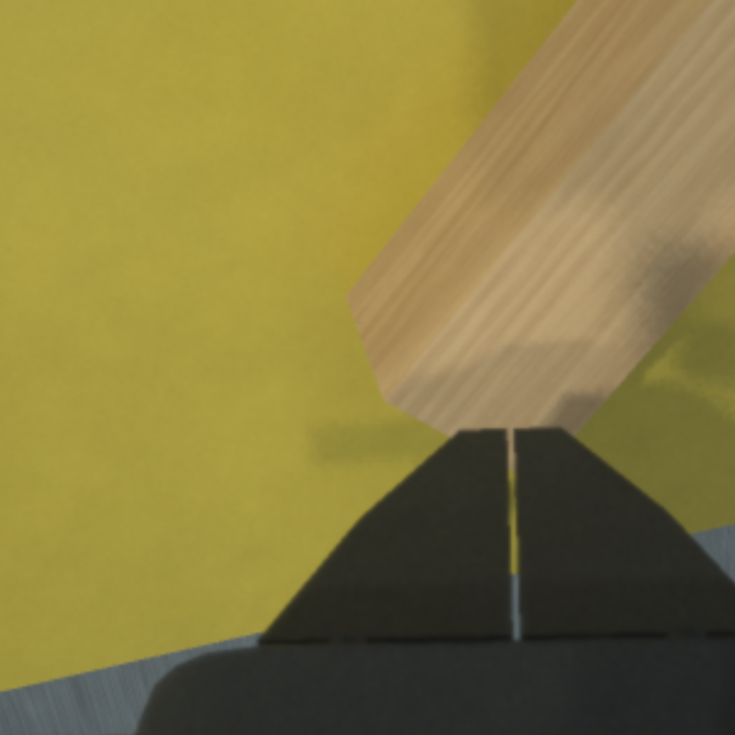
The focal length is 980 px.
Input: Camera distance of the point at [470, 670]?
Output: 9 centimeters.
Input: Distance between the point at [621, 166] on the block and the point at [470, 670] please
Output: 16.2 centimeters.
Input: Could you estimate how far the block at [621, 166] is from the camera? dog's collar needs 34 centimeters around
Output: 22.5 centimeters.
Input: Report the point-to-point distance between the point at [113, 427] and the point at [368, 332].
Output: 8.6 centimeters.
